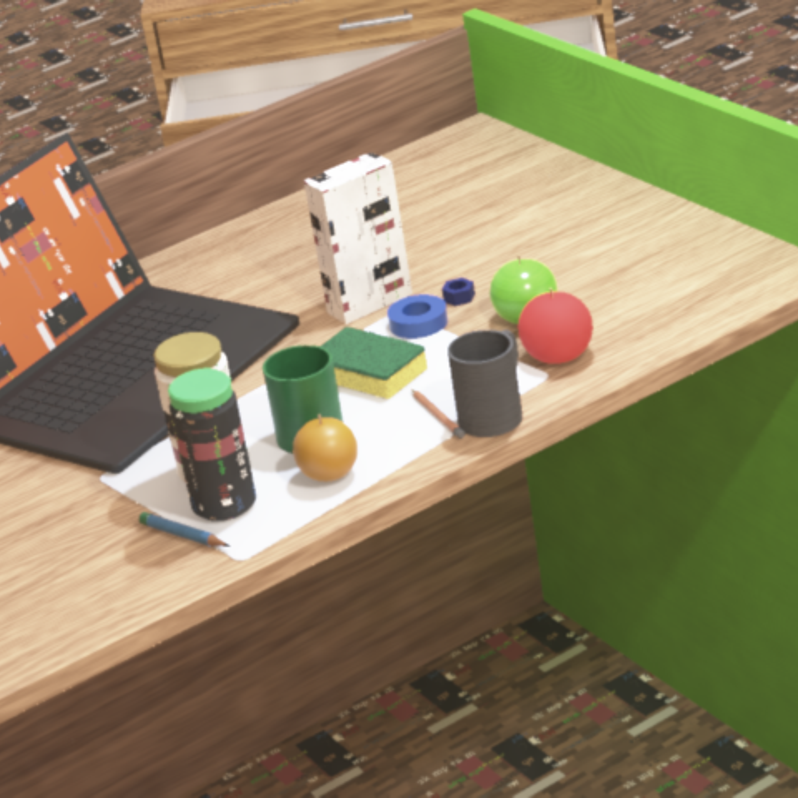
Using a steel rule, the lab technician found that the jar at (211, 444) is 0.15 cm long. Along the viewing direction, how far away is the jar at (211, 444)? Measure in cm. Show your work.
0.15 cm can't be right, so I'll go by the picture.
Real size ≈ 15.0 cm
Opposite edges: (196, 370), (227, 519)
Size in the image = √((227 - 196)² + (519 - 370)²) = 152 px
Focal length ≈ 2280 px
Depth = focal length × real size / size in the image = 2280 × 15.0 / 152 = 225.0 cm
